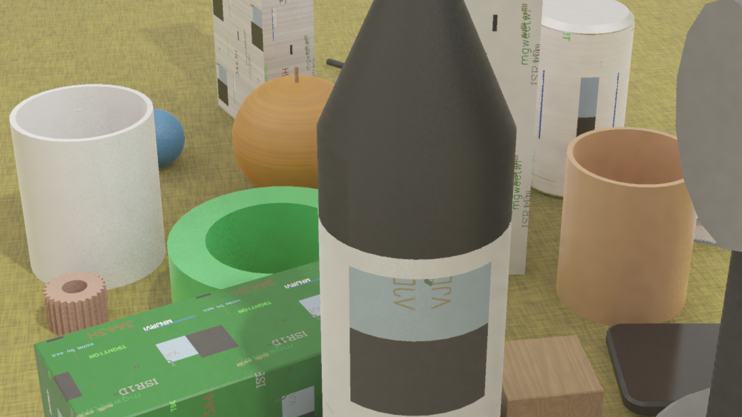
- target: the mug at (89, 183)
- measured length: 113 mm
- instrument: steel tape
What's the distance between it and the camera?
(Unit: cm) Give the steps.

True size = 11.3 cm (as stated)
Opposite edges: (78, 85), (95, 274)
Size in the image = sqrt((95 - 78)**2 + (274 - 85)**2) = 190 px
Focal length ~ 1240 px
Depth = focal length * true size / size in the image = 1240 * 11.3 / 190 = 73.7 cm
